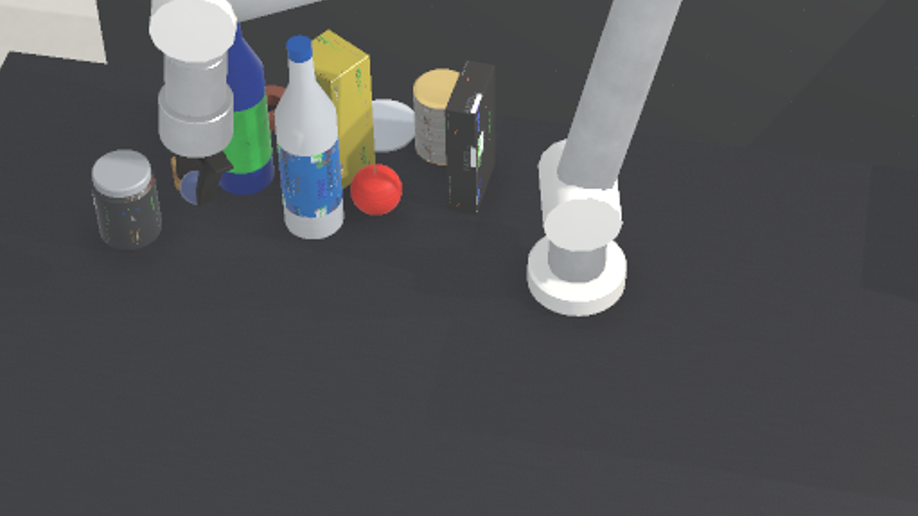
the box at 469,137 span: 0.7 feet.
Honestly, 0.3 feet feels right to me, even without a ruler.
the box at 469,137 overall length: 0.7 feet.
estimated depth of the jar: 8.6 feet.
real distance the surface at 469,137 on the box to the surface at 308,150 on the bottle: 0.7 feet.
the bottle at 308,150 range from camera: 8.5 feet.
